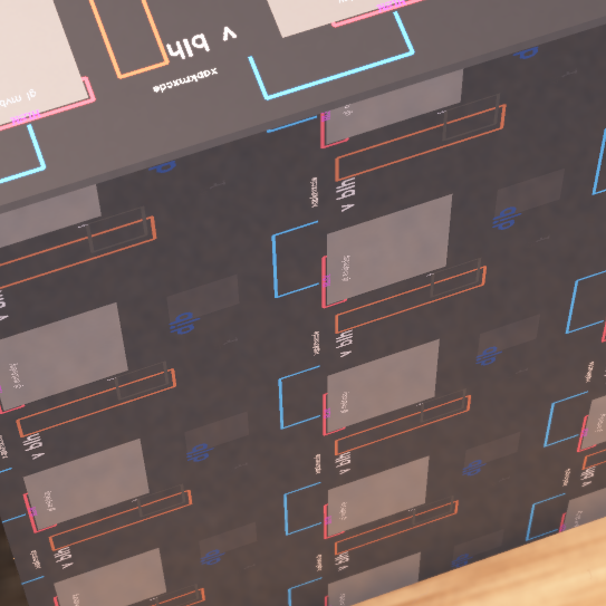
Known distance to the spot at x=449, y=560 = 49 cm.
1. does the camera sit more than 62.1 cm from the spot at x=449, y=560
nope
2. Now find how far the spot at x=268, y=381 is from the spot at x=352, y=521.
7.3 cm
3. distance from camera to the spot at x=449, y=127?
33.4 cm
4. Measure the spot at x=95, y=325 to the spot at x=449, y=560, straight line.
15.8 cm
